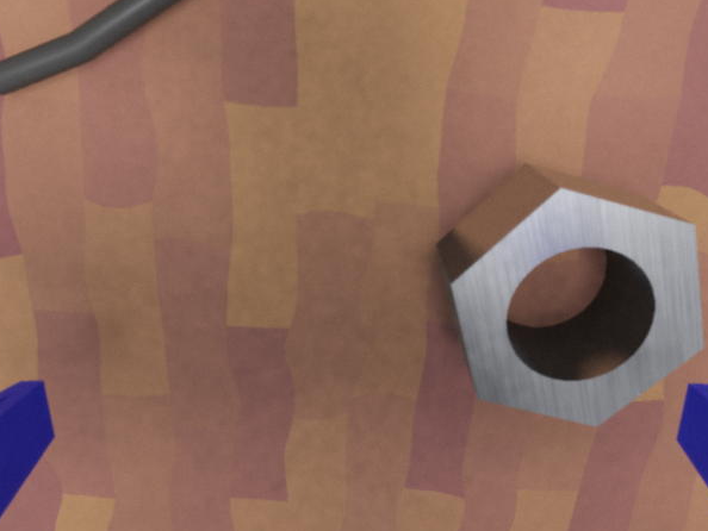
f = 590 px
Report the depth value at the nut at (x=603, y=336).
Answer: 10.8 cm
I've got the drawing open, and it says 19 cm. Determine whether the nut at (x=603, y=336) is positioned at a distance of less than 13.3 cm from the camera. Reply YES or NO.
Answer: NO
